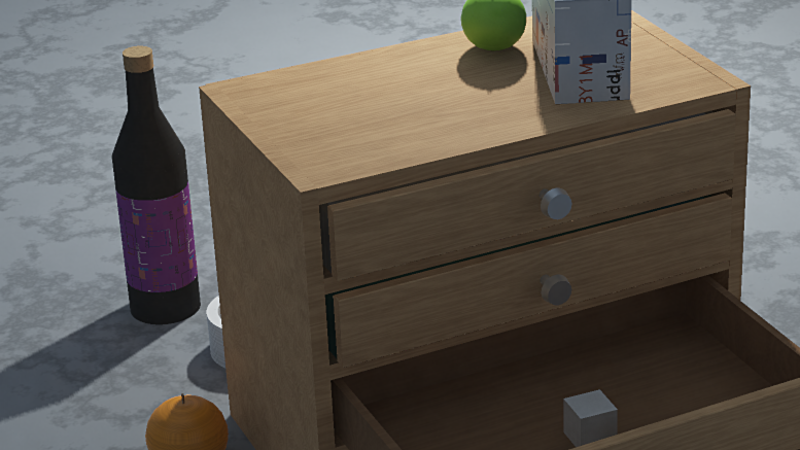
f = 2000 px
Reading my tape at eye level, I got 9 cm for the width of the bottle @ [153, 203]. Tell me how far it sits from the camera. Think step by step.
True size ≈ 9.0 cm (from the question)
Opposite edges: (116, 188), (187, 181)
Size in pixels = √((187 − 116)² + (188 − 181)²) = 71 px
Distance = focal length × true size / size in pixels = 2000 × 9.0 / 71 = 253.5 cm
